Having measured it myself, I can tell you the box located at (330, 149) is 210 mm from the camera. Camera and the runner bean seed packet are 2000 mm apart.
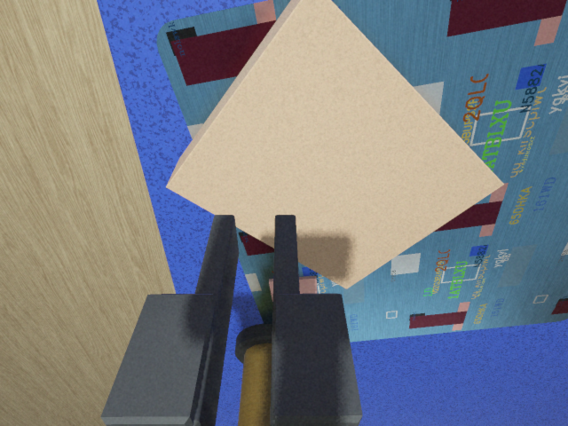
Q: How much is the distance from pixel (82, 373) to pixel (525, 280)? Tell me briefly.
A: I get 2129 mm.
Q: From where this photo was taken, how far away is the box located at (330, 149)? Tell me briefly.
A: It's 210 mm.
